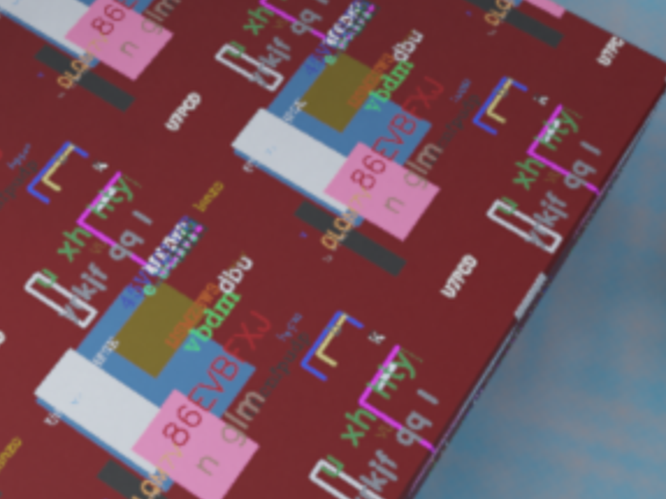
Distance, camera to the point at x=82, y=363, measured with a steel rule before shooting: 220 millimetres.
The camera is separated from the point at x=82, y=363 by 220 millimetres.
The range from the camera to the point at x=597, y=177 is 244 millimetres.
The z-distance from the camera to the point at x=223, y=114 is 243 millimetres.
